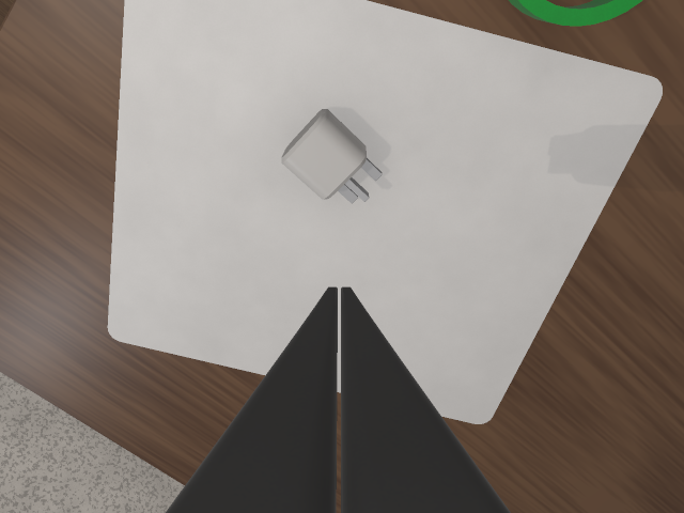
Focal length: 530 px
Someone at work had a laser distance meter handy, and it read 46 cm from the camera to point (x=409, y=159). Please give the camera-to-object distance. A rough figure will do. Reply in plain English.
It's 46 cm away.
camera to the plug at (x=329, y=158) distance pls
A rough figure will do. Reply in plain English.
41 cm.
